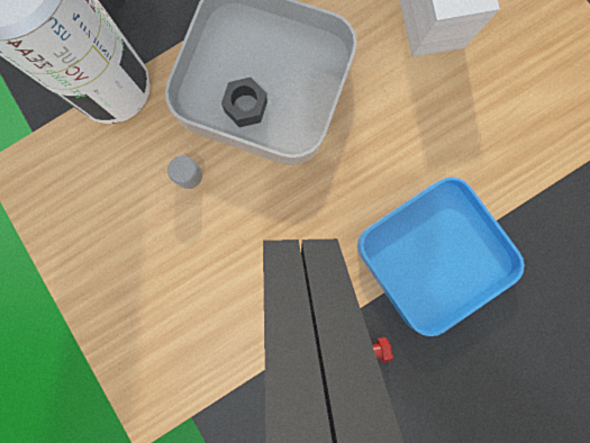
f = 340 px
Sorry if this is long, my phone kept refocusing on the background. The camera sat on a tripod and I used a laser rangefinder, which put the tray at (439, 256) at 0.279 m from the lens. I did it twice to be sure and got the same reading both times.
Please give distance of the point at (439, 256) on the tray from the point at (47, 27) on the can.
0.296 m.

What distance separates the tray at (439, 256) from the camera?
0.279 m.

